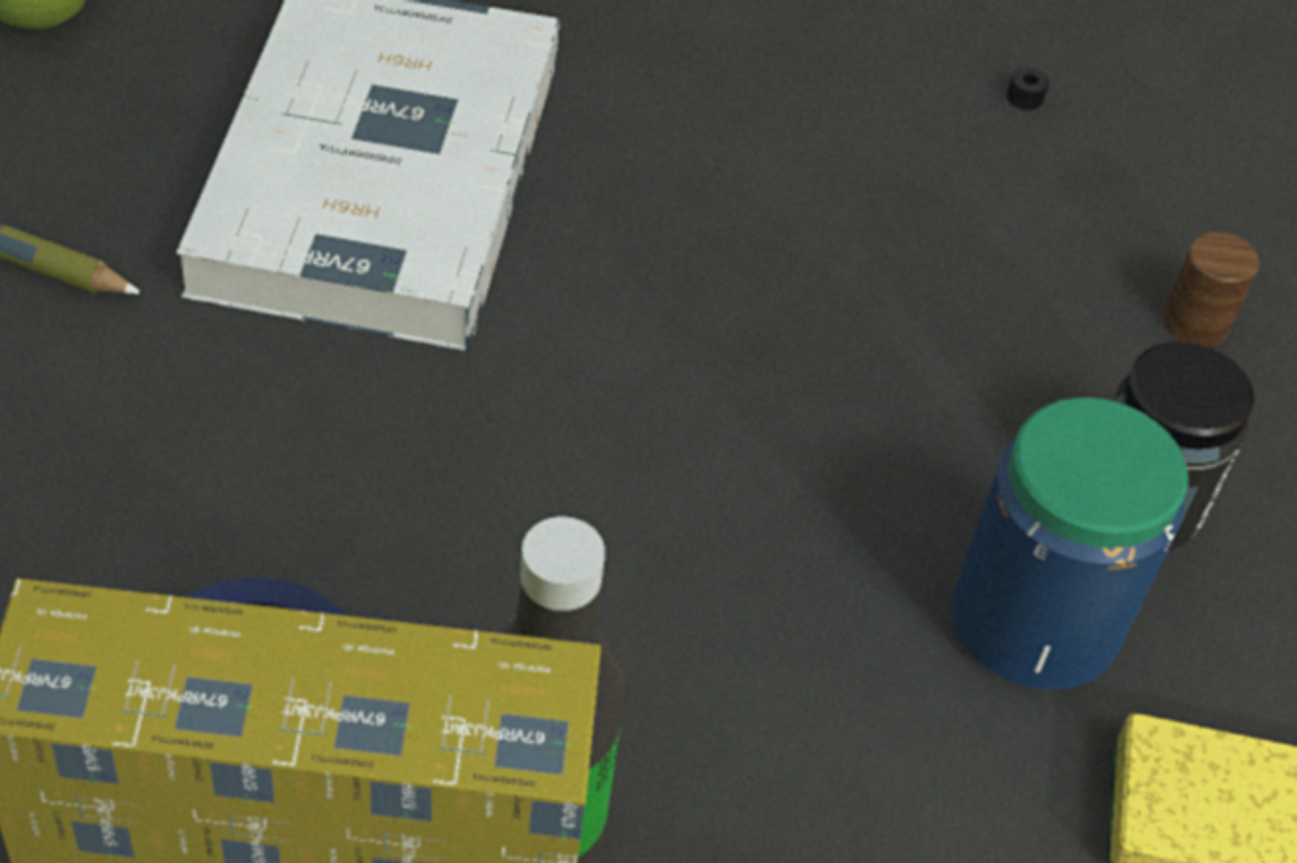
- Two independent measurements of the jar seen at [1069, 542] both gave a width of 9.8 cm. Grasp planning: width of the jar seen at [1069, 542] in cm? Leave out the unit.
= 9.8
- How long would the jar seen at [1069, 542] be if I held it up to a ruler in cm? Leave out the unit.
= 17.6
